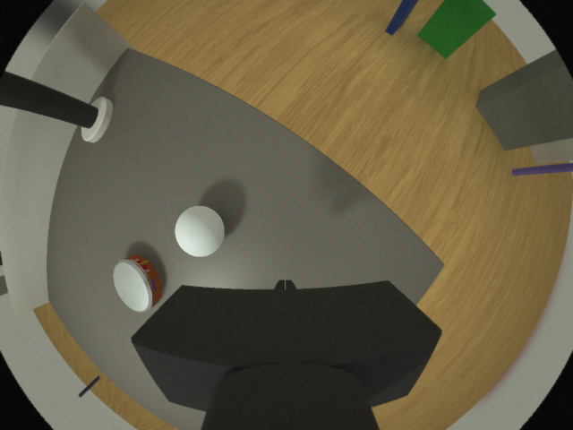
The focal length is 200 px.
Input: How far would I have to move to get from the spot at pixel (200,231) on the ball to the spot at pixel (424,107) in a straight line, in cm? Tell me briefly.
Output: They're about 122.8 centimetres apart.
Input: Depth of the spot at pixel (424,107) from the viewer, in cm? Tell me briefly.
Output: Roughly 80 centimetres from the viewpoint.
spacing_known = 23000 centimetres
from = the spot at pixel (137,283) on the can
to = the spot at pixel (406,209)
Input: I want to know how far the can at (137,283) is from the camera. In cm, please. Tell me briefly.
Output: The camera is 20.6 centimetres from the can at (137,283).
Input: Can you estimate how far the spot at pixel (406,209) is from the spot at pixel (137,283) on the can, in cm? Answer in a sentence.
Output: I think there's been a mix-up: it looks like 102.5 centimetres, not 23000 centimetres.
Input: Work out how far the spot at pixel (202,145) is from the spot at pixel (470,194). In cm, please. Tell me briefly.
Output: Somewhere around 136.4 centimetres.
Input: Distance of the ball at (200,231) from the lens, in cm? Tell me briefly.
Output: The ball at (200,231) sits about 17.9 centimetres away.
